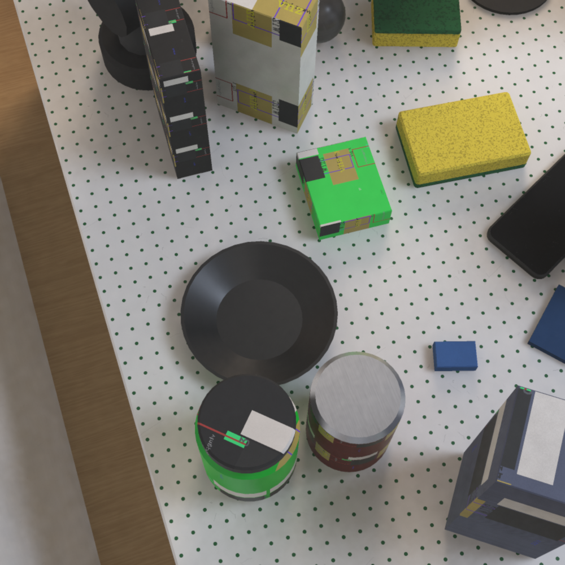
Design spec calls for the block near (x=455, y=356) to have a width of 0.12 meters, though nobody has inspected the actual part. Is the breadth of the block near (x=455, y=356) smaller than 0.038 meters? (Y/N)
Y.

